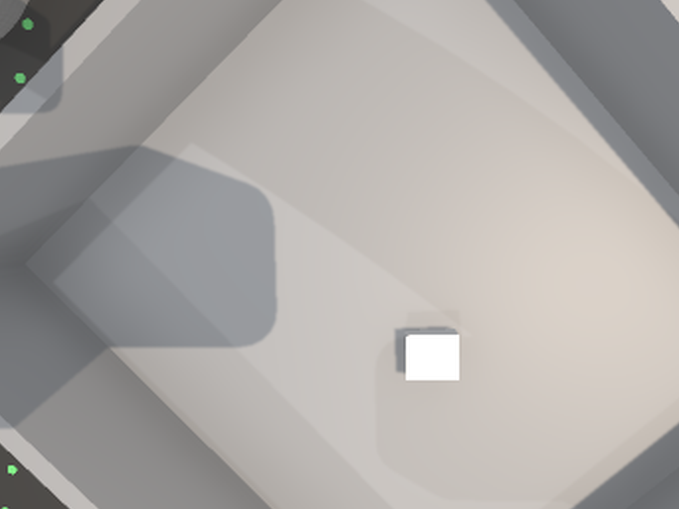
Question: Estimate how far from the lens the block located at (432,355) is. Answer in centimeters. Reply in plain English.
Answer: The block located at (432,355) sits 25.2 cm from the camera.

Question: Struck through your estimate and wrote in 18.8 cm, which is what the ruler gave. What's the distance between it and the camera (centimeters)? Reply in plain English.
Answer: The block located at (432,355) is at a depth of 18.8 cm.

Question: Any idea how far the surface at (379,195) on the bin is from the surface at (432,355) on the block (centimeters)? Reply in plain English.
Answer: Taking depth into account, the surface at (379,195) on the bin and the surface at (432,355) on the block are 5.9 cm apart.

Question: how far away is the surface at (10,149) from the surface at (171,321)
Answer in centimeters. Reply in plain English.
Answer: The distance from the surface at (171,321) to the surface at (10,149) is 8.2 cm.

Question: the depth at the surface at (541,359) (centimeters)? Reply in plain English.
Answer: The surface at (541,359) sits 19.3 cm from the camera.

